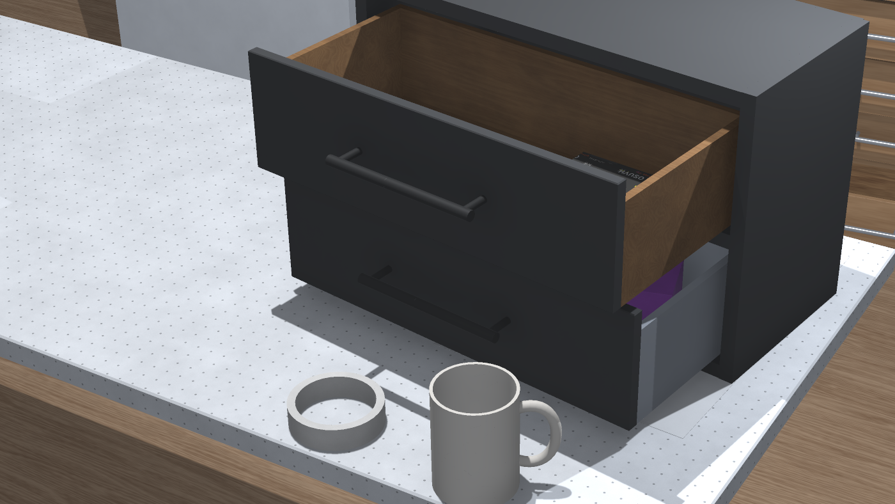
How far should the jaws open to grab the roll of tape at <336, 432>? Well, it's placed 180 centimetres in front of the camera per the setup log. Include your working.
Distance from the camera ≈ 180.0 cm (from the question)
Opposite edges: (288, 415), (385, 407)
Size in the image = √((385 - 288)² + (415 - 407)²) = 97 px
Focal length ≈ 1660 px
Physical size = distance from the camera × size in the image / focal length = 180.0 × 97 / 1660 = 10.5 cm
